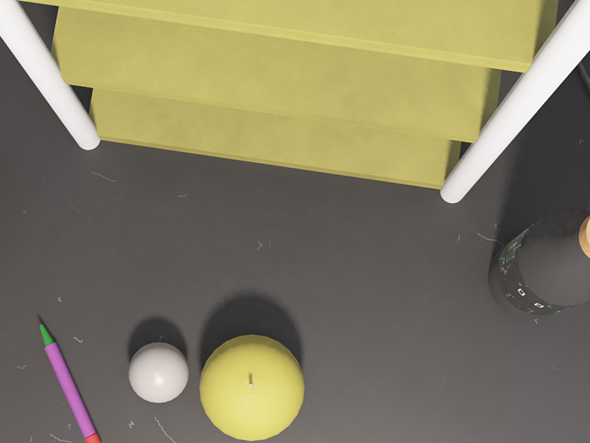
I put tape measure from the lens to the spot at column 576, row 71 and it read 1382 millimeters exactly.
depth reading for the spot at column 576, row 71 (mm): 1382
